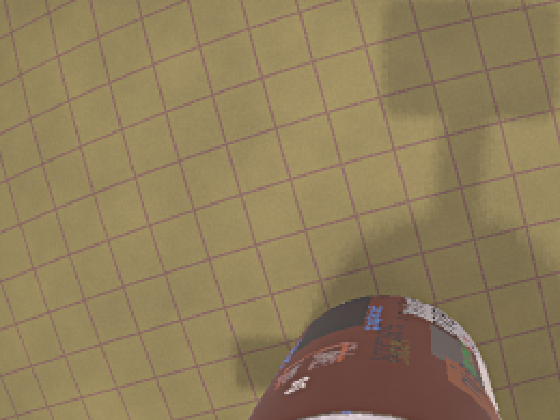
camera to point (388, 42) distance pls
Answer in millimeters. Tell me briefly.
Maybe 212 mm.
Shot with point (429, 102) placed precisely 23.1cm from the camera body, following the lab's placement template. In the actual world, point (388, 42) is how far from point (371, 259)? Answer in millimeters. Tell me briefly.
It comes to 81 mm.
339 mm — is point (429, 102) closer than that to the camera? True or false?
true
